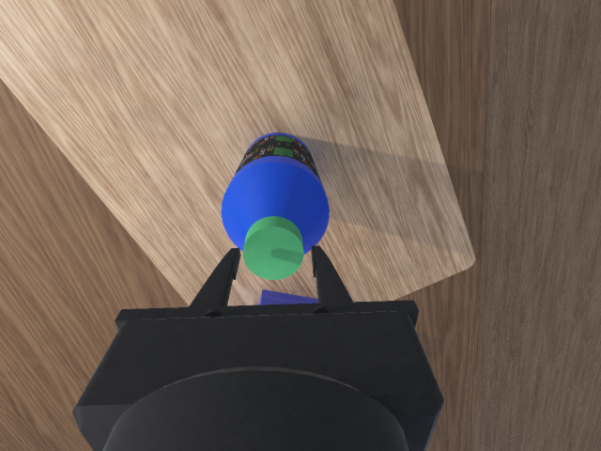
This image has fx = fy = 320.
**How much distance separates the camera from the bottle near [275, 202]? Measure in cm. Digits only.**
17.6

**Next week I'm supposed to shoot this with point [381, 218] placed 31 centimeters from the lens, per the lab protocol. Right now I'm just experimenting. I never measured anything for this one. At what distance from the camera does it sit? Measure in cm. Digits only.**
33.8

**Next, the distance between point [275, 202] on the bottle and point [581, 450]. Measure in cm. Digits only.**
283.3

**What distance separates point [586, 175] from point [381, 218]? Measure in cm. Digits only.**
135.8

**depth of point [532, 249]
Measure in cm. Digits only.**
136

